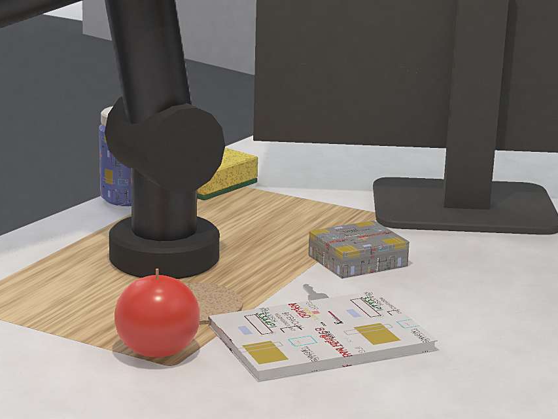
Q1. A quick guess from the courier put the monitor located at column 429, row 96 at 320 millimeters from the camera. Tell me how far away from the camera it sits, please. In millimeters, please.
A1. 1485 millimeters

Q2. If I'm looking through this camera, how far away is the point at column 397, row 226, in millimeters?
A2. 1456 millimeters

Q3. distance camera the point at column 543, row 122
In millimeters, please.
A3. 1490 millimeters

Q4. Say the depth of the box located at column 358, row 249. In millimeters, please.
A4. 1310 millimeters

